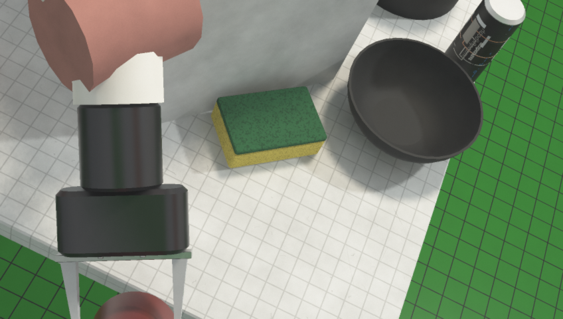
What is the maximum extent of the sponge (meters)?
The longest visible dimension of the sponge is 0.117 m.
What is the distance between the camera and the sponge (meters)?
Relative to the camera, the sponge sits at a depth of 0.979 m.
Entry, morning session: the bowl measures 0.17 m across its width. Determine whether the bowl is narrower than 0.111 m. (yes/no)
no
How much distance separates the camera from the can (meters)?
The can sits 1.075 m from the camera.
